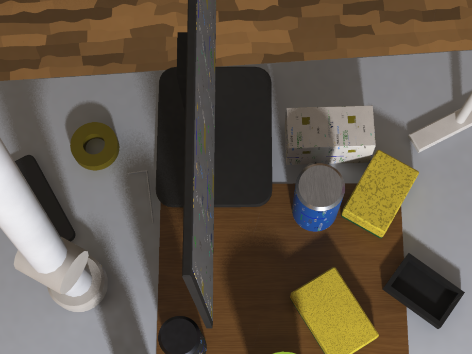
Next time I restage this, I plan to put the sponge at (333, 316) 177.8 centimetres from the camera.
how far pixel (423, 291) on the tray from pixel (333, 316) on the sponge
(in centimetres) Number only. 14
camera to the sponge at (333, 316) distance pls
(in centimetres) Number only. 114.3
